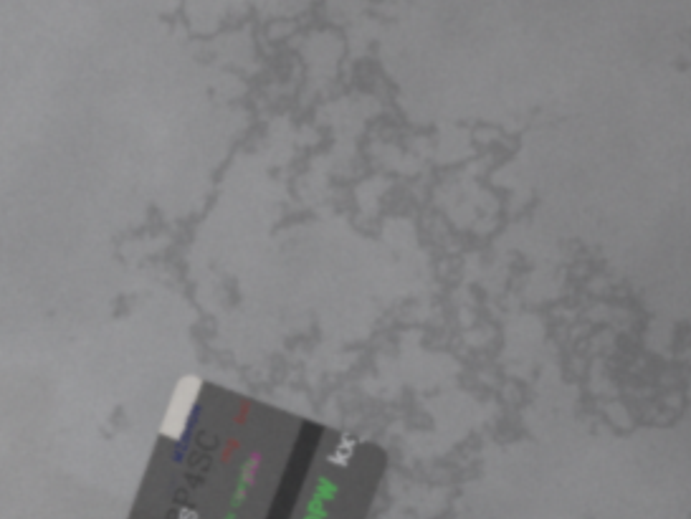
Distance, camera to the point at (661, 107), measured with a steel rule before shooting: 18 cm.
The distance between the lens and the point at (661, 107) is 18 cm.
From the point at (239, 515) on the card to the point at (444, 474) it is 5.1 cm.
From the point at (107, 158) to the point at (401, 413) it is 9.2 cm.
